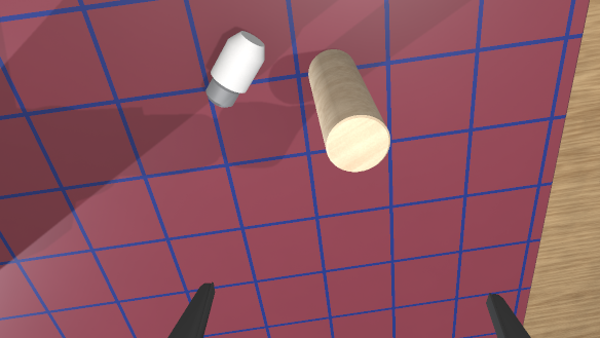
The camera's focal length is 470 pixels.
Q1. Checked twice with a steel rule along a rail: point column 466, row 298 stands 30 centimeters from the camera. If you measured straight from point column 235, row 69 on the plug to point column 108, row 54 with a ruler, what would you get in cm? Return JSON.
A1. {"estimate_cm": 5.7}

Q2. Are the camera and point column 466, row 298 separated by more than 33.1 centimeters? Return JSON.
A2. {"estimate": false}

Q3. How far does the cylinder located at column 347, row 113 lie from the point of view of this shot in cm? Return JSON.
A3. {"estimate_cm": 15.2}

